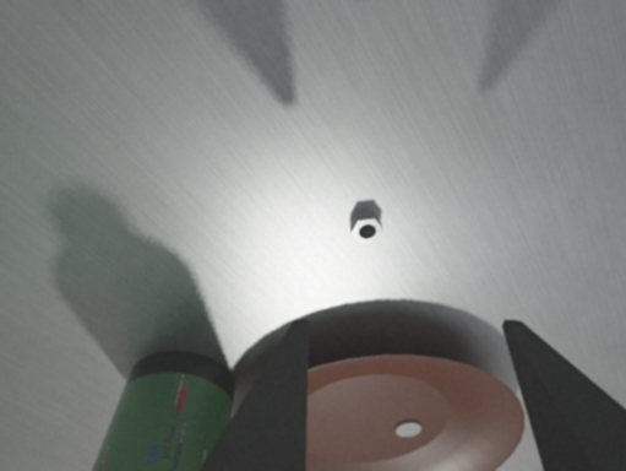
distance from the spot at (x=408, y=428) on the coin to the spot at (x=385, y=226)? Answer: About 171 millimetres
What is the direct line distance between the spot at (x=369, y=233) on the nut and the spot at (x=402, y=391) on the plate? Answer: About 129 millimetres
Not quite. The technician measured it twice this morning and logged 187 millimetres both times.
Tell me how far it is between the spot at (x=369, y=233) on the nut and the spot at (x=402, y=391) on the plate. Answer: 187 millimetres
